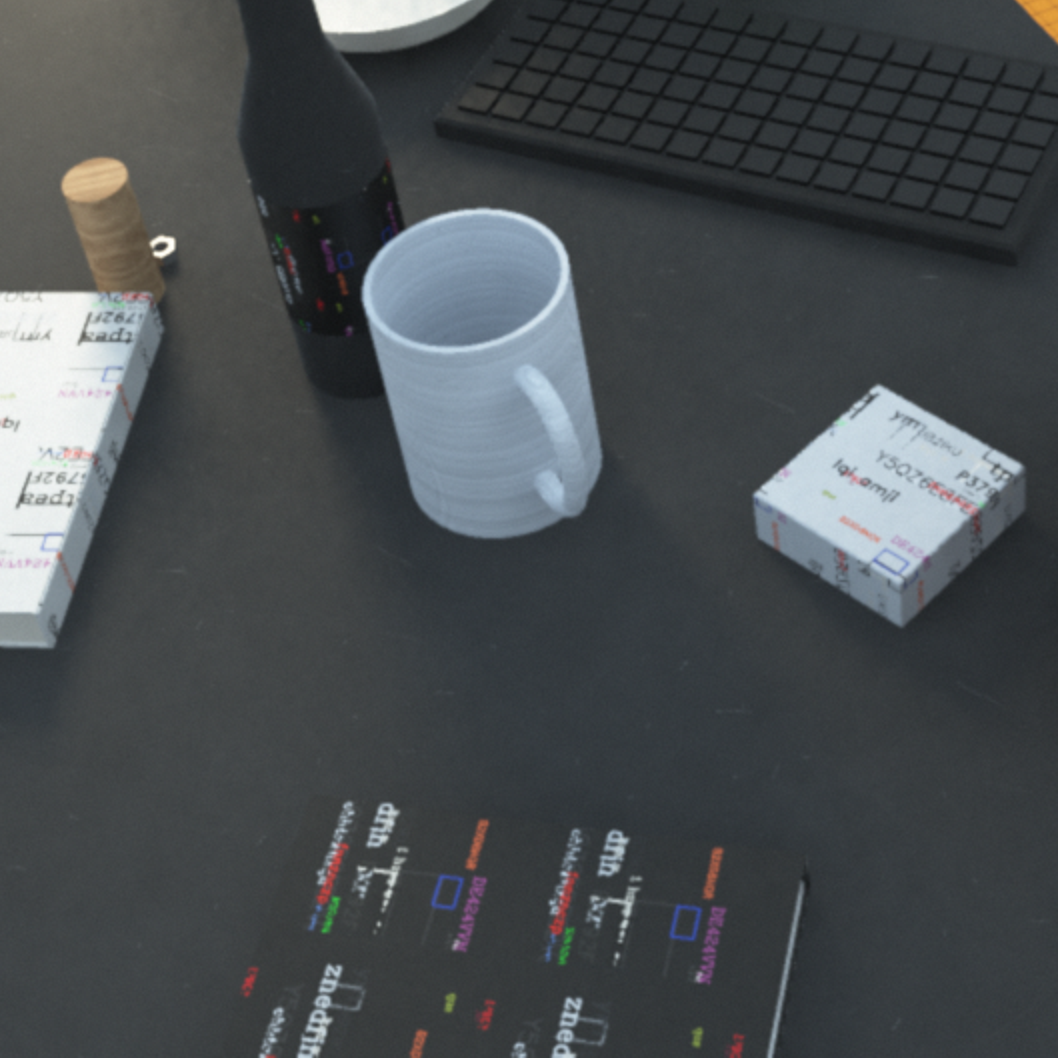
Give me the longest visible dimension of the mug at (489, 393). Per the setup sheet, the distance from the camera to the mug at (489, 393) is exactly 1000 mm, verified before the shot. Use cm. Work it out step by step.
Depth = 100.0 cm, as given
Opposite edges: (452, 212), (516, 534)
Size in the image = √((516 - 452)² + (534 - 212)²) = 328 px
Focal length ≈ 2490 px
Physical size = depth × size in the image / focal length = 100.0 × 328 / 2490 = 13.2 cm
